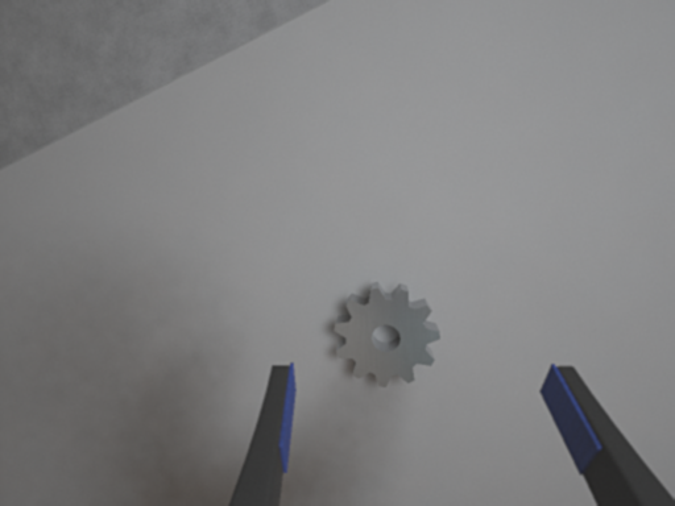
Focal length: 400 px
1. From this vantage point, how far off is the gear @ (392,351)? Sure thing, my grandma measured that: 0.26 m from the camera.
0.26 m
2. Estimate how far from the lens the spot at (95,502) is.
~0.32 m
